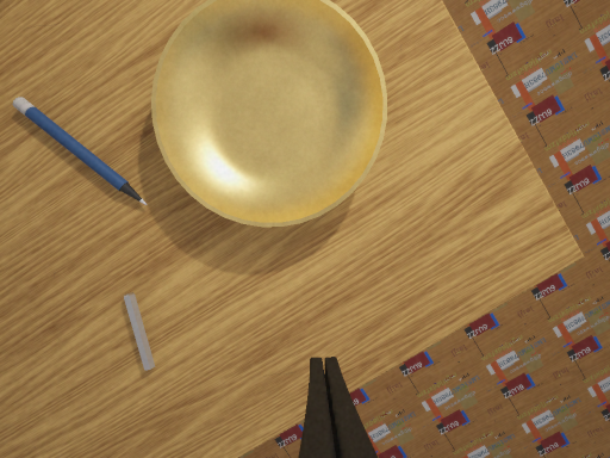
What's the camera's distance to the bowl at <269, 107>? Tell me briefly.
The z-distance from the camera to the bowl at <269, 107> is 26.9 cm.
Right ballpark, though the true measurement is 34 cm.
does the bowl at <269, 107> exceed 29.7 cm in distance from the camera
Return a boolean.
True
